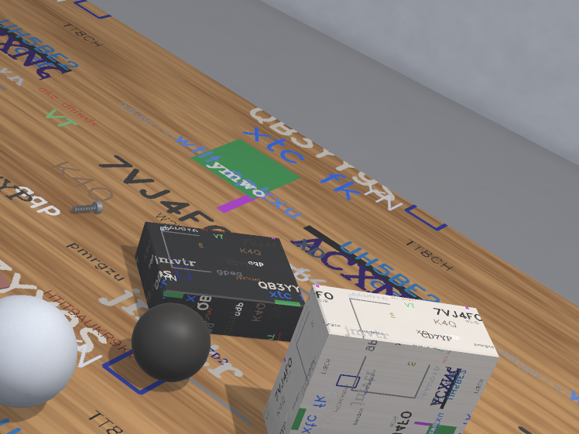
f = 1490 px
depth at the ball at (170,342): 78.2 centimeters
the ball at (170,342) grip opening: 4.2 centimeters
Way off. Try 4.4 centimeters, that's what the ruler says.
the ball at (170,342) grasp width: 4.4 centimeters
